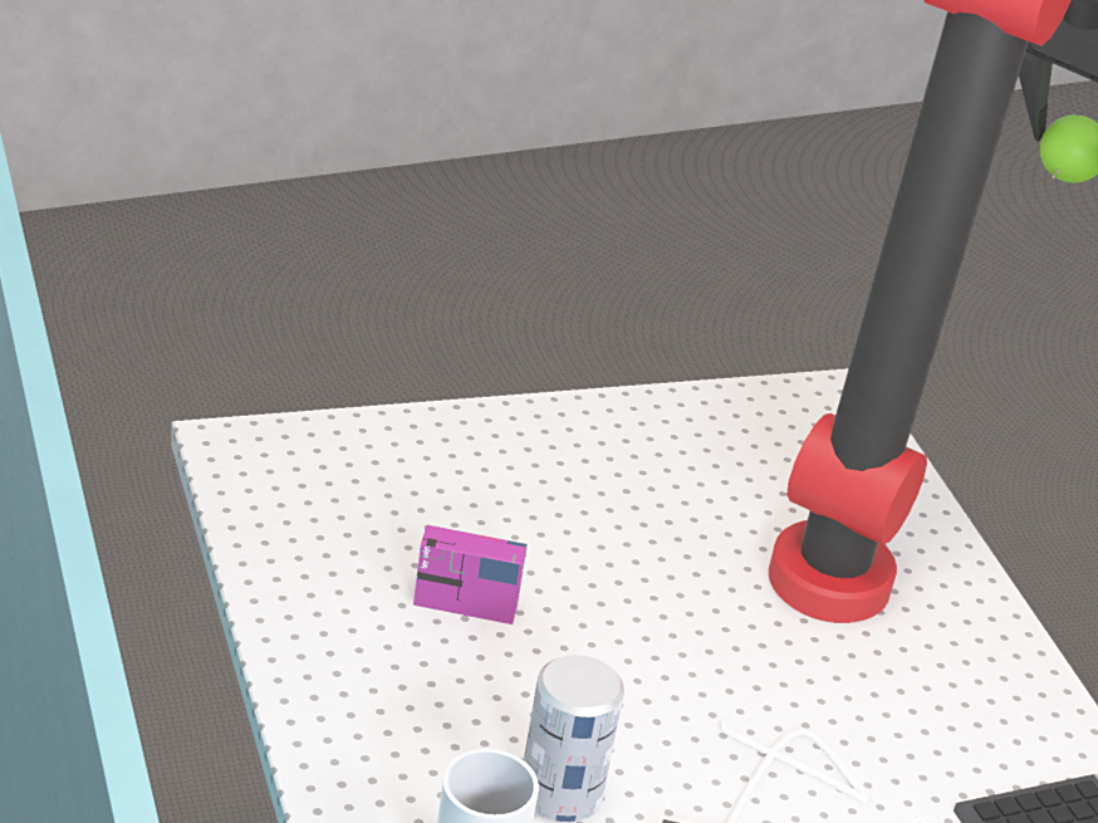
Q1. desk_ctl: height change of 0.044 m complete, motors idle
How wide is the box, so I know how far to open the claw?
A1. 0.09 m

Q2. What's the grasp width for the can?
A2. 0.06 m

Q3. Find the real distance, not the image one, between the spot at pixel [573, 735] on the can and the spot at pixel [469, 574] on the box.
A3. 0.25 m

